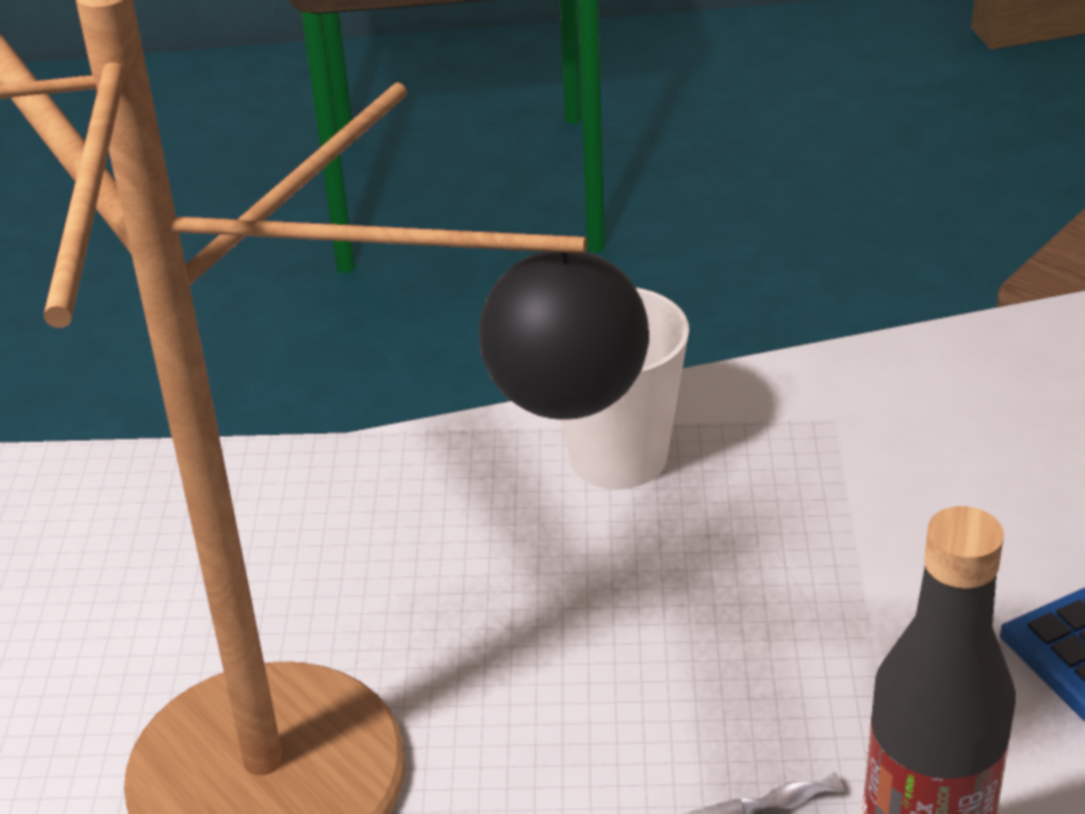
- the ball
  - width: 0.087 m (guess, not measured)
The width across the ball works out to 0.065 m.
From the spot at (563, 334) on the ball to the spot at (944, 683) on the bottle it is 0.226 m.
